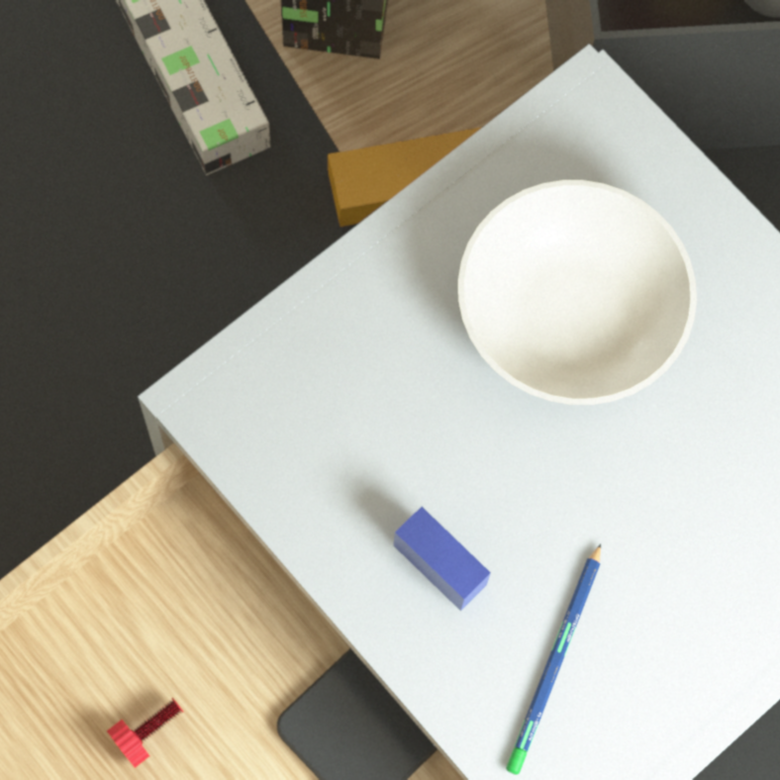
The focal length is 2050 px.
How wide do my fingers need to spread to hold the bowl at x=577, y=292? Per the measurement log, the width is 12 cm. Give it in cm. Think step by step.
Physical span ≈ 12.0 cm (as stated)
There's nothing to calculate: the width is 12.0 cm.
